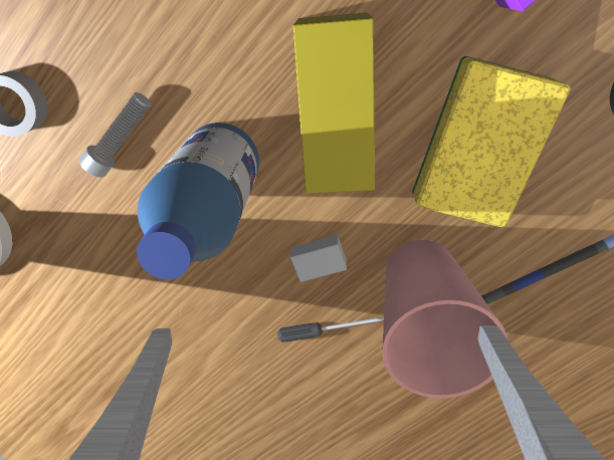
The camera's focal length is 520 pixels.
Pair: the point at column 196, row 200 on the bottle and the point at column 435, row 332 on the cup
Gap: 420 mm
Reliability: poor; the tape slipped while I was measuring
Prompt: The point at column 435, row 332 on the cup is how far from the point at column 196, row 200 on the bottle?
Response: About 242 mm.

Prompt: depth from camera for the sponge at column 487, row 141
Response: About 389 mm.

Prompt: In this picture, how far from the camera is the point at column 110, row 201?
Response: About 455 mm.

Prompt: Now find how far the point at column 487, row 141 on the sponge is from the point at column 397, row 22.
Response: About 109 mm.

